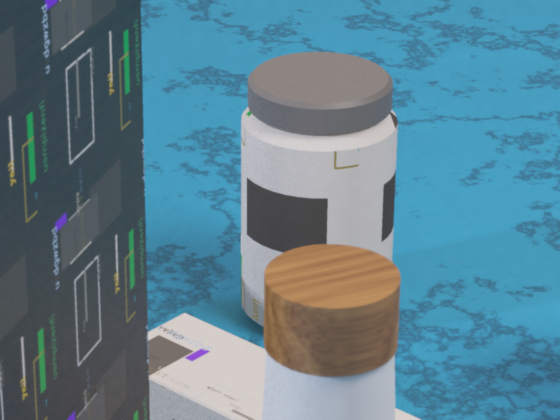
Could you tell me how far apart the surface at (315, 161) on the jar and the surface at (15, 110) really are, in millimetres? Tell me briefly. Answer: 338 mm
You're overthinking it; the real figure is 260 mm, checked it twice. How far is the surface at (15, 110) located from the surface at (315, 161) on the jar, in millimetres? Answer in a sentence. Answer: It comes to 260 mm.
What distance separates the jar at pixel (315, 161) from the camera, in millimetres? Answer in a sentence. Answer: The camera is 626 mm from the jar at pixel (315, 161).
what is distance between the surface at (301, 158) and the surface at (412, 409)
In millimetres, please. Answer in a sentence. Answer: I get 88 mm.
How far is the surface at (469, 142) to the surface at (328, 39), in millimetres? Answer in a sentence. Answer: It comes to 130 mm.
